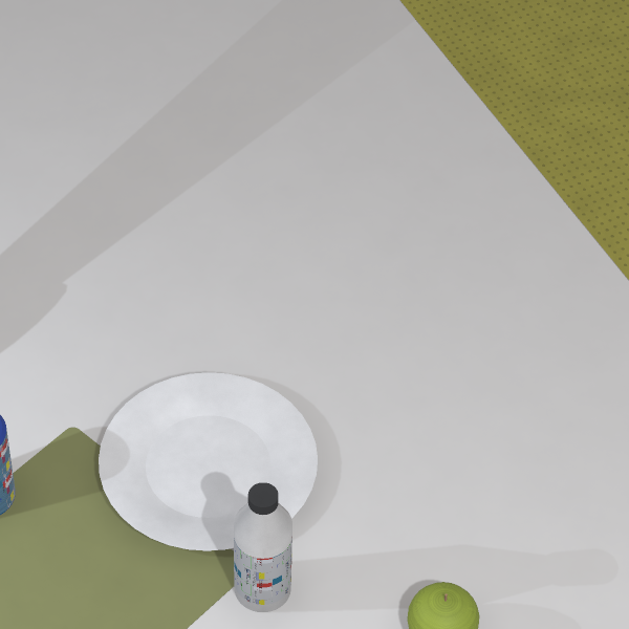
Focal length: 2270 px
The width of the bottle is 0.06 m.
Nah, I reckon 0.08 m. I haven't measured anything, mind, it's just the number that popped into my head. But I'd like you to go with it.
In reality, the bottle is 0.06 m wide.
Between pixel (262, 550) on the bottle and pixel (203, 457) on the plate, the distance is 0.23 m.
